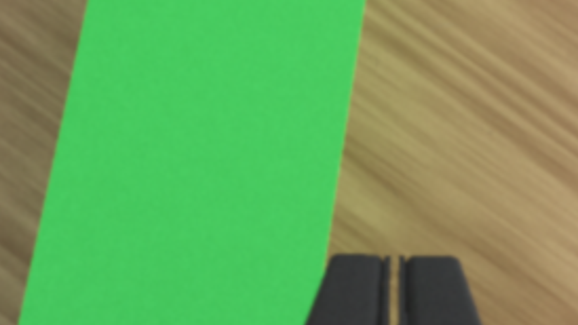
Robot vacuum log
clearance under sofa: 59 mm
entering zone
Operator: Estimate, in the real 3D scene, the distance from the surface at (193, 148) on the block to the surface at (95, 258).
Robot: 27 mm
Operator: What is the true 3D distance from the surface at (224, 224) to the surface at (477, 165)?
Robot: 85 mm
